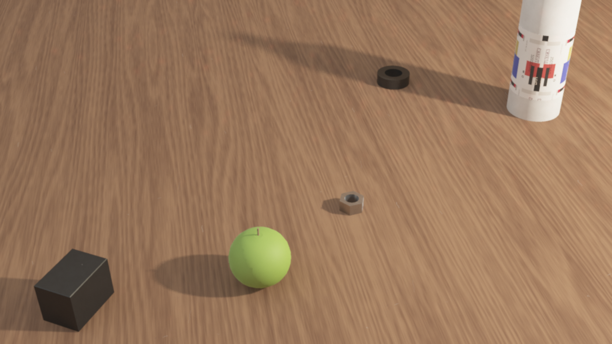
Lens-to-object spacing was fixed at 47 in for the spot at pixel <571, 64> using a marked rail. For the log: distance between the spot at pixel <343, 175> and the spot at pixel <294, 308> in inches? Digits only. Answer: 9.4
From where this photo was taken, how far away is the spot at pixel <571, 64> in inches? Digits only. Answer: 47
